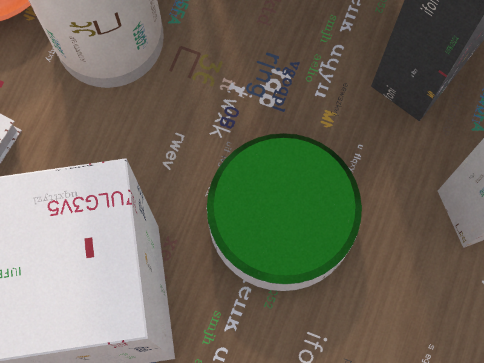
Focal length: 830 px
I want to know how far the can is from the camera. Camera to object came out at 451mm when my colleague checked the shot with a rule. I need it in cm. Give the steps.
Depth = 45.1 cm (your figure)
No estimate is needed, so the answer is 45.1 cm.
